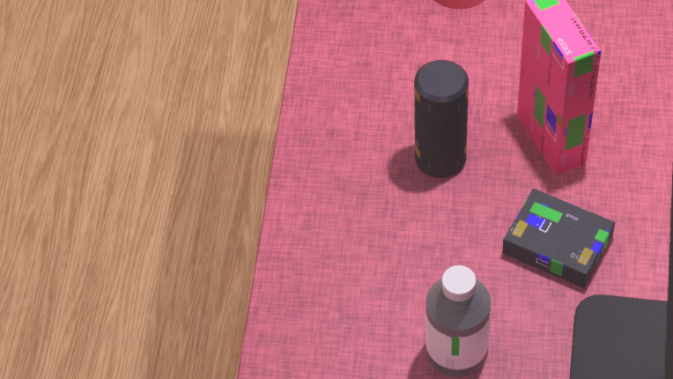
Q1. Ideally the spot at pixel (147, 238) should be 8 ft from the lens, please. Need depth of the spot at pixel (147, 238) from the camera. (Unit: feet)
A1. 9.2

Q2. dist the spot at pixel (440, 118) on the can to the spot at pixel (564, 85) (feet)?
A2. 0.4

